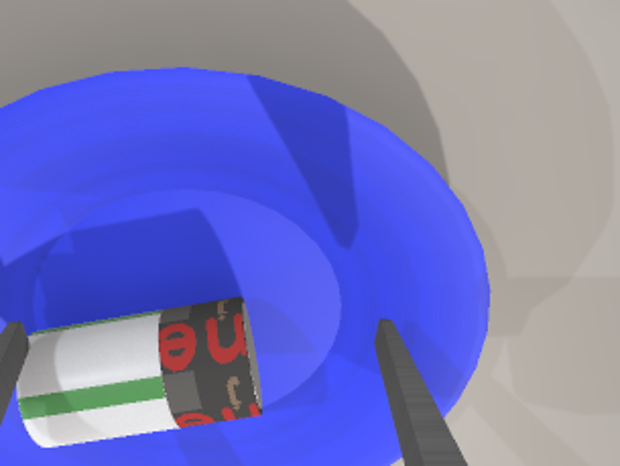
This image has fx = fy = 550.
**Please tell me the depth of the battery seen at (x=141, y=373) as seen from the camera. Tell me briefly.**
Roughly 13.3 cm.

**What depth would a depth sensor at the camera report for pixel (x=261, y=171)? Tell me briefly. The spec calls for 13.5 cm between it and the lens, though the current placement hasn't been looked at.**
13.4 cm from the camera.

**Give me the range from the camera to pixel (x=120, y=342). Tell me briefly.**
About 13.6 cm.

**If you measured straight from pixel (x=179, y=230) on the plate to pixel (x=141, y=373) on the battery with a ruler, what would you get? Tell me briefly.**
Straight line: 3.9 cm.

